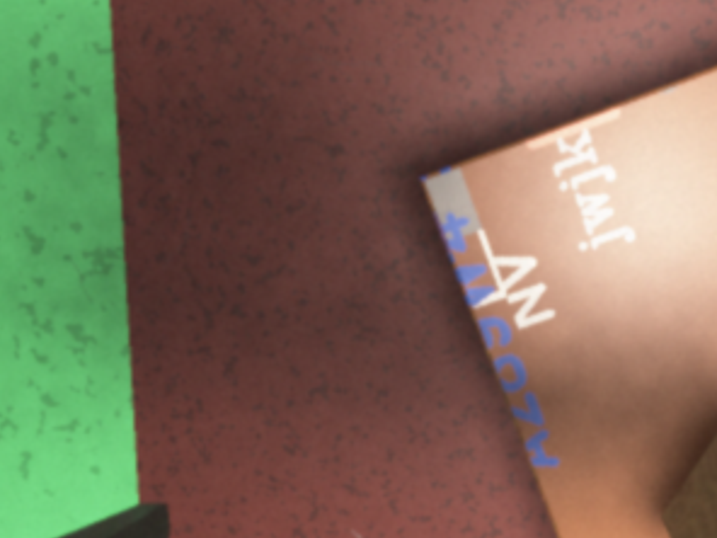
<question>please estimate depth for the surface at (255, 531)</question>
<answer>roughly 20.9 centimeters</answer>
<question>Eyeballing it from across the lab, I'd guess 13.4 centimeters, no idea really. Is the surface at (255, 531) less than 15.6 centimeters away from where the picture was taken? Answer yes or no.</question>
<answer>no</answer>
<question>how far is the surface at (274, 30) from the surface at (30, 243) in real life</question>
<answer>roughly 9 centimeters</answer>
